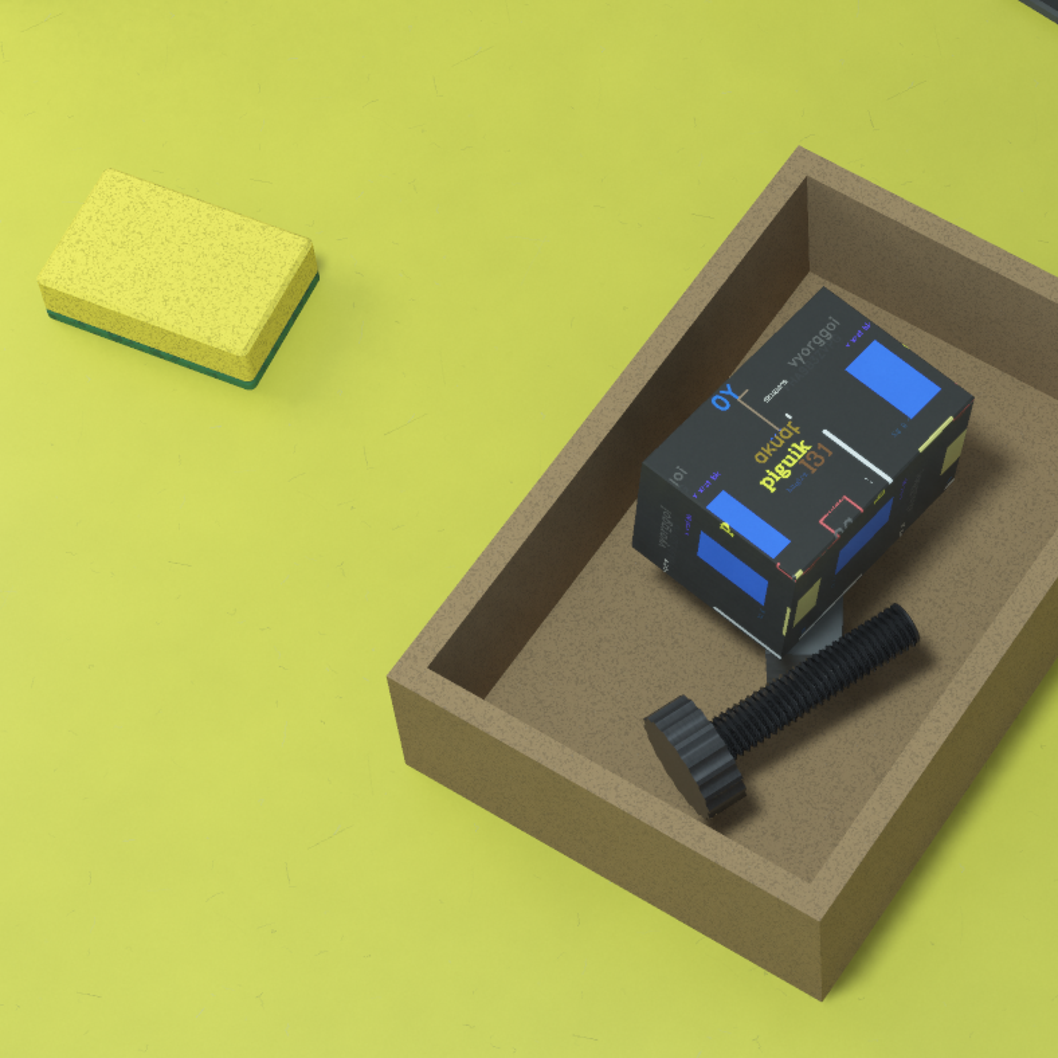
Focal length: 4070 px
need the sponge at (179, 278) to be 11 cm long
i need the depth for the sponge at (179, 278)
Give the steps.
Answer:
Actual size: about 10.5 cm
Opposite edges: (63, 236), (294, 320)
Apparent size = sqrt((294 - 63)^2 + (320 - 236)^2) = 246 px
Distance = focal length * actual size / apparent size = 4070 * 10.5 / 246 = 173.7 cm
